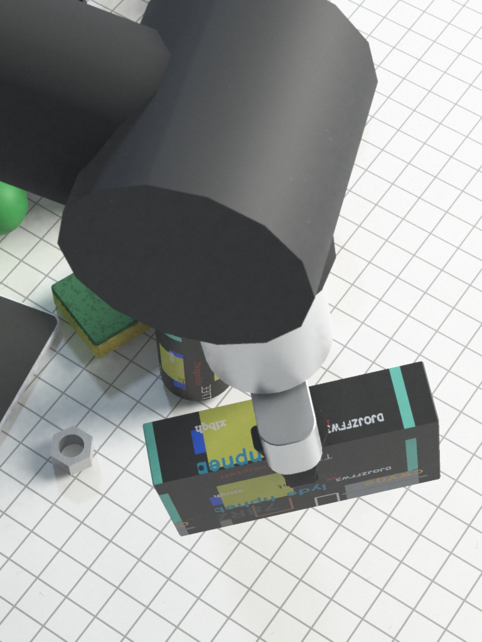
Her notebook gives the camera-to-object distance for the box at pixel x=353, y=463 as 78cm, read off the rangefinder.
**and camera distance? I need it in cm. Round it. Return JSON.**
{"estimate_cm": 78}

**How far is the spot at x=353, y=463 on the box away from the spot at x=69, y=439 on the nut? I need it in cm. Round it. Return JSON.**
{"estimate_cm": 40}

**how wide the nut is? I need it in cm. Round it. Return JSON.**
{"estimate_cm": 3}

